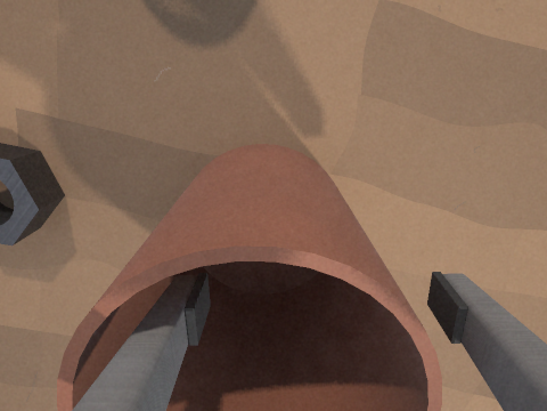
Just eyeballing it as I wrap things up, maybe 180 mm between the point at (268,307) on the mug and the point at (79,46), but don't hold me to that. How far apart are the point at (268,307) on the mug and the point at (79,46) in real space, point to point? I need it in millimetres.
Around 142 mm.

